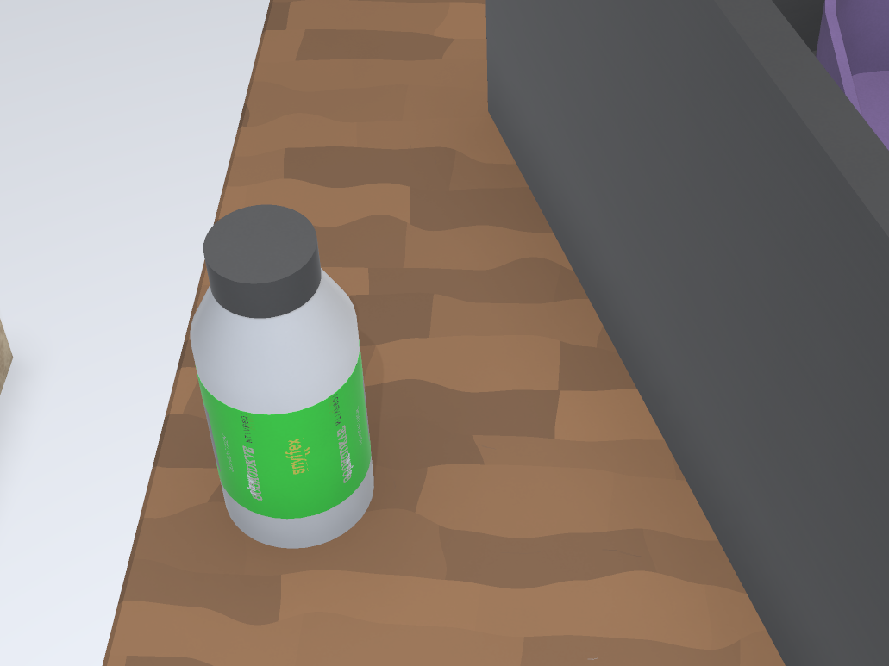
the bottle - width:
45mm
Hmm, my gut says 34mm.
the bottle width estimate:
45mm
